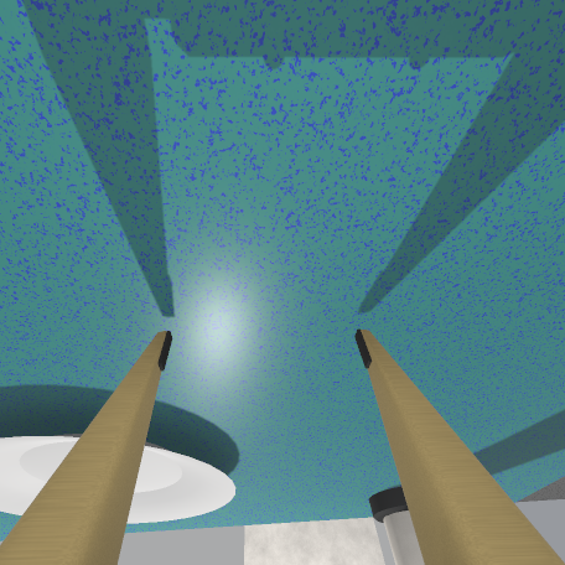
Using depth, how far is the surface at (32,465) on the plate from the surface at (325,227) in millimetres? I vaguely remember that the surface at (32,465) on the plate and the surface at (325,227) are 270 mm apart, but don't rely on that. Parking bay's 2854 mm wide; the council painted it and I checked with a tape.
301

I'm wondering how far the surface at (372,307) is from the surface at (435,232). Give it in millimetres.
42

